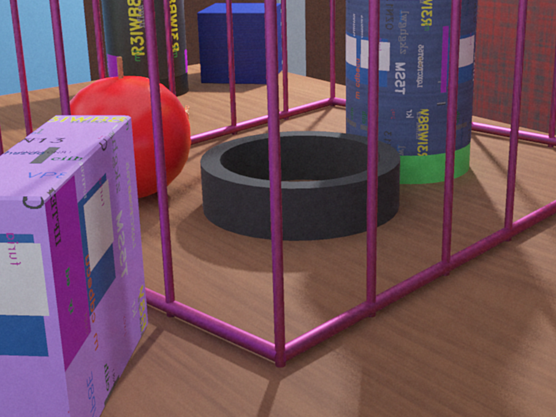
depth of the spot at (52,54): 1036 millimetres
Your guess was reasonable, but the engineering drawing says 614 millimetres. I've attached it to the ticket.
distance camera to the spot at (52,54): 614 millimetres
